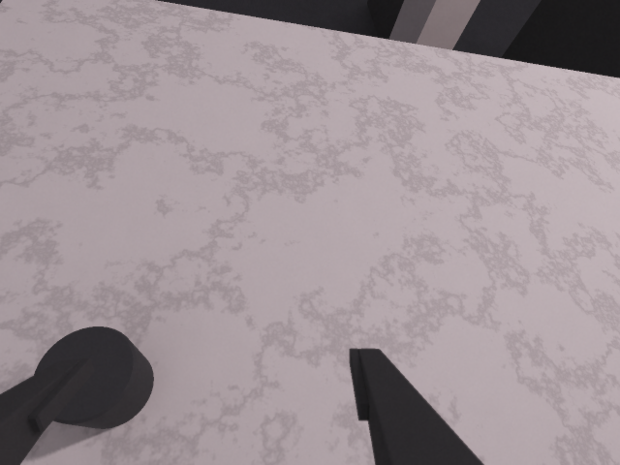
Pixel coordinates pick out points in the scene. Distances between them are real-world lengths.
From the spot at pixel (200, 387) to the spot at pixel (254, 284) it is 70mm.
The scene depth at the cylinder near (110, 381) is 149mm.
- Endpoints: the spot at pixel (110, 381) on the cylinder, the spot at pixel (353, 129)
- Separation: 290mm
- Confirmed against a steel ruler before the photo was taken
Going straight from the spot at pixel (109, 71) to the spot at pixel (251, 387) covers 309mm.
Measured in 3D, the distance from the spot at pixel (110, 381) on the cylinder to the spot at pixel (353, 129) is 290mm.
